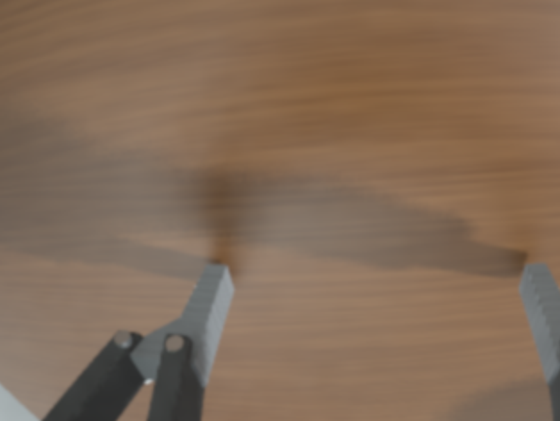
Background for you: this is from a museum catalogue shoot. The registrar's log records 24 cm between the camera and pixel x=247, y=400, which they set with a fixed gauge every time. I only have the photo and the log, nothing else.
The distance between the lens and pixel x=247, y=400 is 24 cm.
